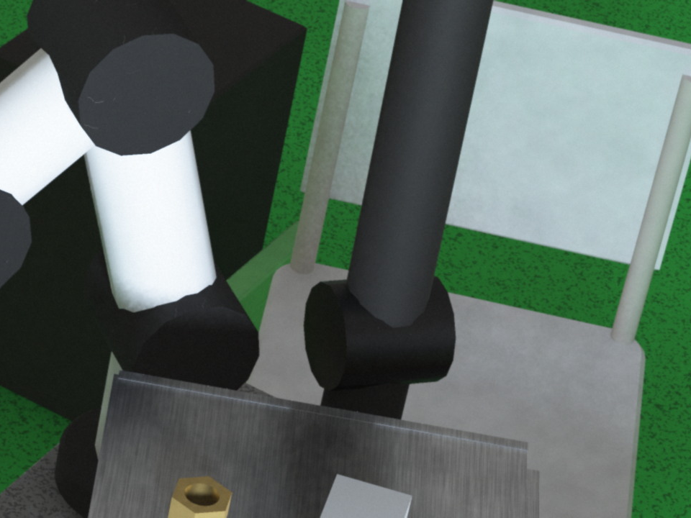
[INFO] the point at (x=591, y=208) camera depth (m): 3.99
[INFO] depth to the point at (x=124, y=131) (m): 2.63
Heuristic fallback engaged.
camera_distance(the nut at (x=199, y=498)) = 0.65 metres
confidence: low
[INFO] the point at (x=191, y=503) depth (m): 2.44
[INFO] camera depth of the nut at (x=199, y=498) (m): 2.47
